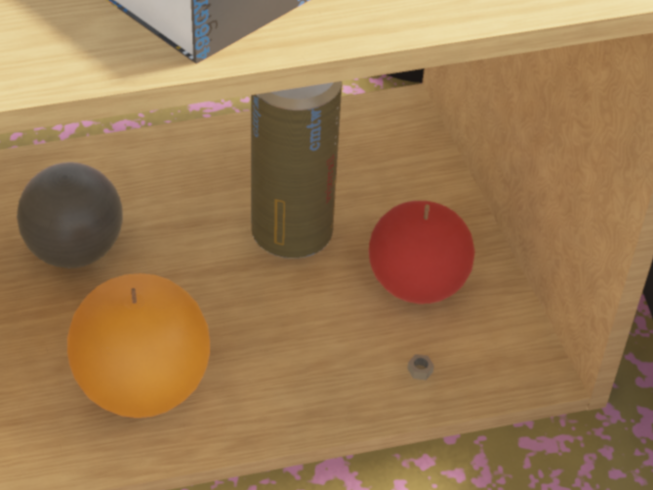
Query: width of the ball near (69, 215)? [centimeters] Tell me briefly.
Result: Roughly 6.5 cm.
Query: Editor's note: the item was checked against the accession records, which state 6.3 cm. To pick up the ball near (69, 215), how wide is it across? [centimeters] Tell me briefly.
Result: 6.3 cm
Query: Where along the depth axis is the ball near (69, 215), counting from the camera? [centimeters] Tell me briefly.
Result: Depth: 73.8 cm.
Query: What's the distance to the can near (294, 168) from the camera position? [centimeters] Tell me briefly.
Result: 72.3 cm from the camera.
